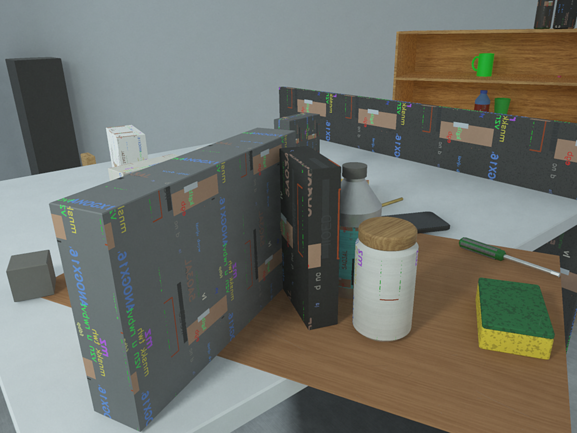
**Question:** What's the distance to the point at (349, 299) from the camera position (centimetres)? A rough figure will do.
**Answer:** Maybe 60cm.

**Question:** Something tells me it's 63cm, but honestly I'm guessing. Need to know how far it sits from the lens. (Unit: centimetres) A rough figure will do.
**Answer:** It's 60cm away.

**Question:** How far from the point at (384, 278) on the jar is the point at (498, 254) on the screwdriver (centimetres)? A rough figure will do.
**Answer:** 28cm

